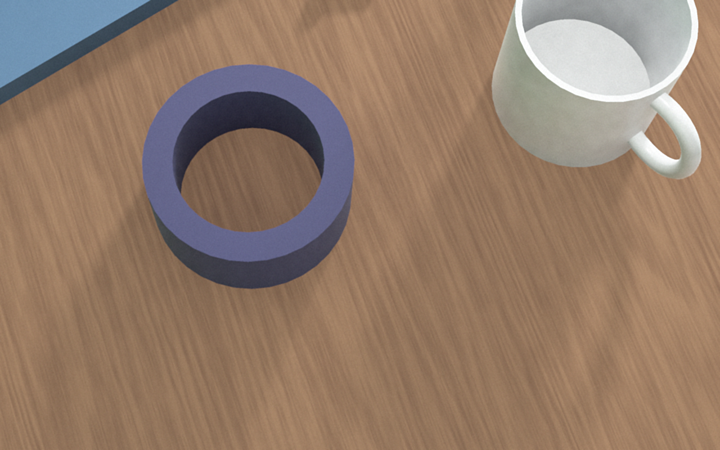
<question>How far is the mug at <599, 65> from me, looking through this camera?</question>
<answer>Approximately 0.736 metres.</answer>
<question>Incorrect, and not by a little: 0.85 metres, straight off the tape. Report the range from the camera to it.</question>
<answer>Depth: 0.85 metres.</answer>
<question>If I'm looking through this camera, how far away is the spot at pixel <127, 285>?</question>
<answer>Depth: 0.795 metres.</answer>
